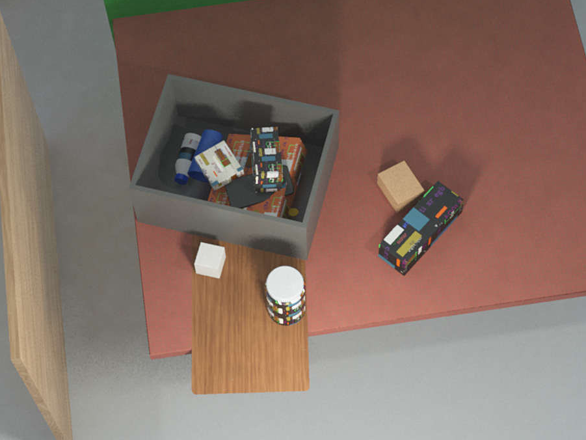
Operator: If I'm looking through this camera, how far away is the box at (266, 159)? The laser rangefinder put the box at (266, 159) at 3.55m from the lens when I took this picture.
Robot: 3.55m
